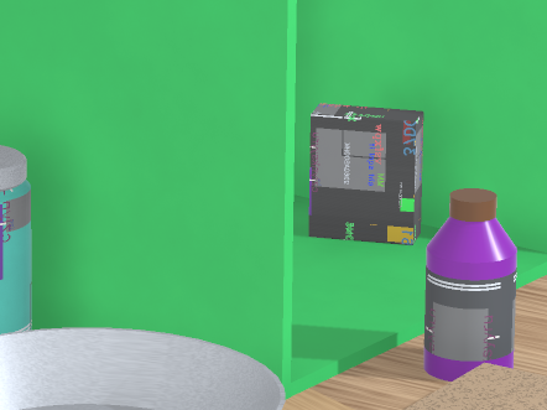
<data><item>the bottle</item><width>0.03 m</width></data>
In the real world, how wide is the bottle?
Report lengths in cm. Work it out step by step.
True size: about 3.0 cm (given)
No estimate is needed, so the answer is 3.0 cm.
